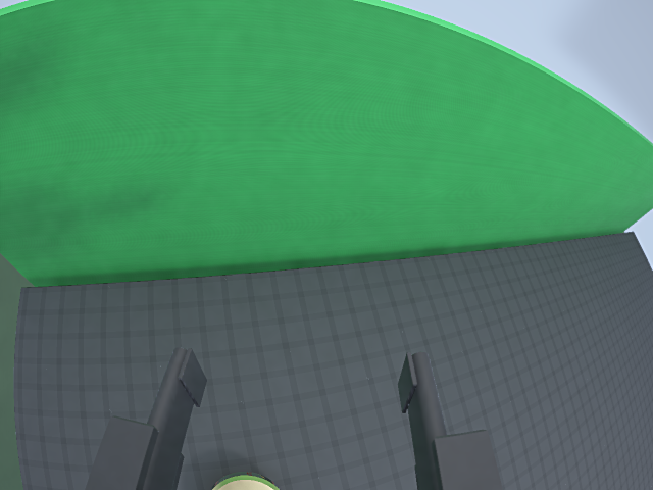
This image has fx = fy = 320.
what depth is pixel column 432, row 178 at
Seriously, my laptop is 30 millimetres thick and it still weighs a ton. About 360 millimetres.
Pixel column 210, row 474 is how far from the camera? About 273 millimetres.
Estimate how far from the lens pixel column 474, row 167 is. About 358 millimetres.
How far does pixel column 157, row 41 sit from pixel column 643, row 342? About 1163 millimetres.
